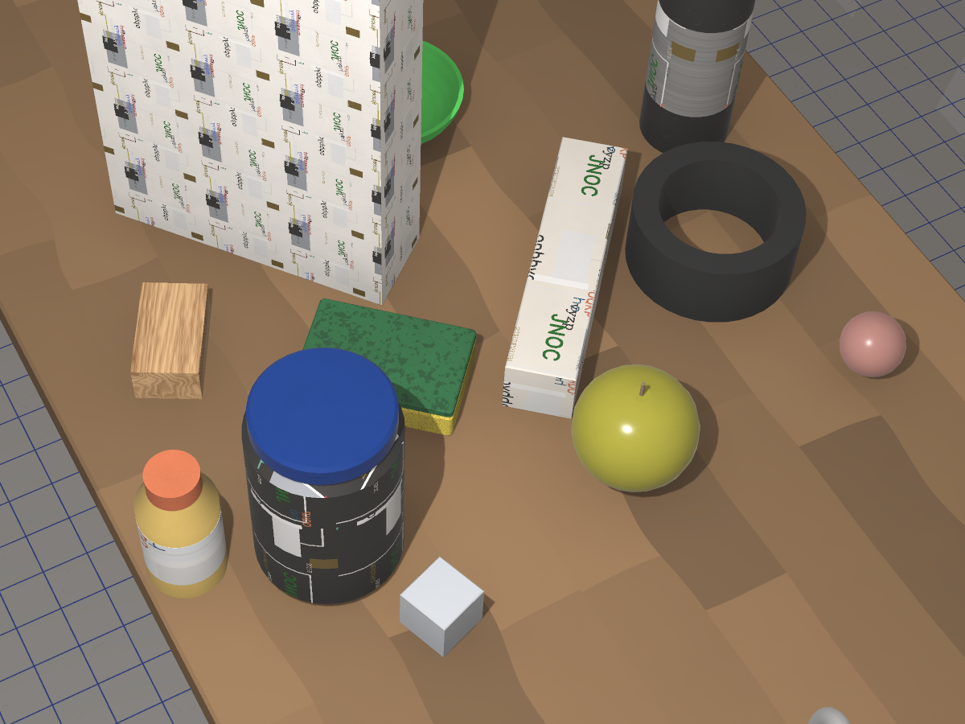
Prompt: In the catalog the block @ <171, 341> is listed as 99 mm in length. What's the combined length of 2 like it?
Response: 198 mm

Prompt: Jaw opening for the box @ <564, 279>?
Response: around 60 mm

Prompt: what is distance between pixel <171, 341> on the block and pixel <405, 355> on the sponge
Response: around 193 mm

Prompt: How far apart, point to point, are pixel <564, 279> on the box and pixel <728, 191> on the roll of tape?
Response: around 198 mm

